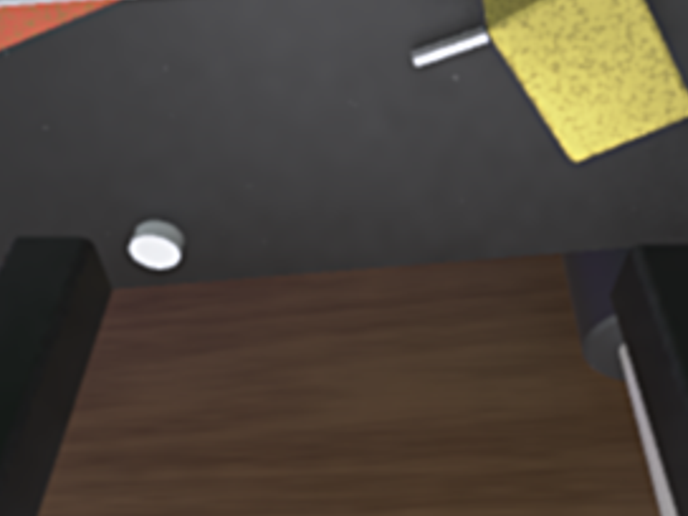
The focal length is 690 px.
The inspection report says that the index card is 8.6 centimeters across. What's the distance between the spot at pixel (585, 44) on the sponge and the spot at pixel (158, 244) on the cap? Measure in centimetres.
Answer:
about 27.1 centimeters
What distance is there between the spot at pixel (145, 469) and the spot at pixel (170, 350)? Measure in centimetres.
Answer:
about 10.4 centimeters
